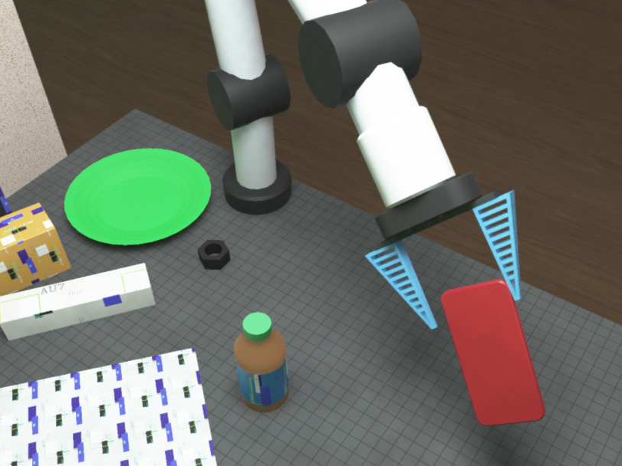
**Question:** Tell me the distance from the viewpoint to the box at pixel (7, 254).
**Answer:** 35.5 in

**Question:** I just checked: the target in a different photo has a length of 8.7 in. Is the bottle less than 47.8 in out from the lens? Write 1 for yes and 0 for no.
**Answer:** 1

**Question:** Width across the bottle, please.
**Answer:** 2.1 in

